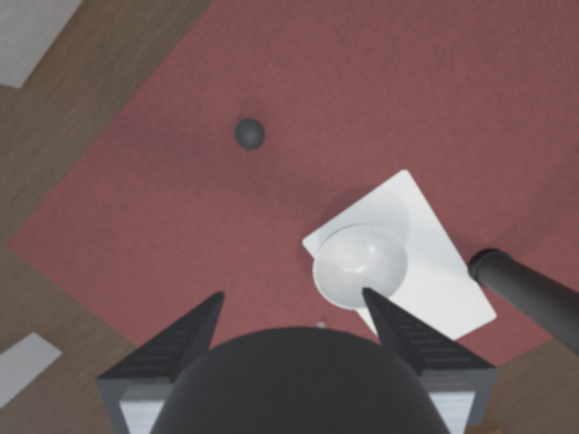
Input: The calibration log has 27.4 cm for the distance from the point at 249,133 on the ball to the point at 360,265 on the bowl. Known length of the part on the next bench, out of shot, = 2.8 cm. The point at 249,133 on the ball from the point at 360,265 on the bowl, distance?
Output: I'll go with the given 27.4 cm.
